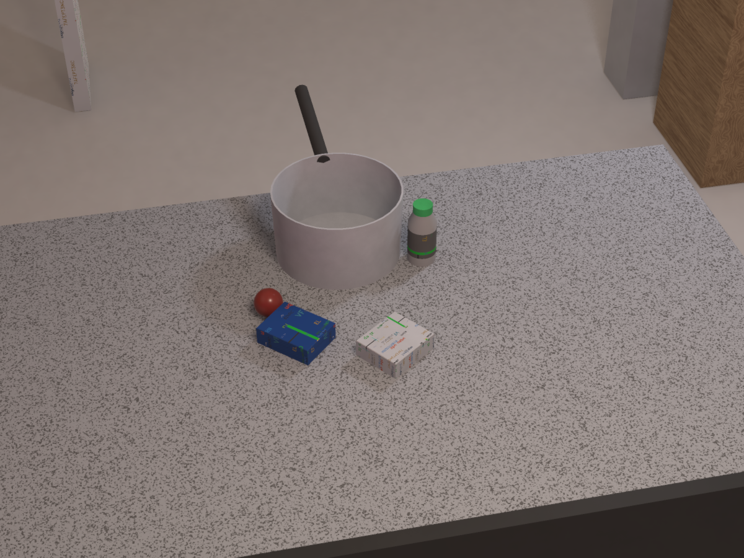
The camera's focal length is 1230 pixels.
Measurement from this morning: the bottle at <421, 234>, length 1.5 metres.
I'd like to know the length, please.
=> It looks closer to 0.11 metres, so I'd double-check that 1.5 metres.
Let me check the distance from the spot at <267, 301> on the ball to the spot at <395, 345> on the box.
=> Around 0.2 metres.
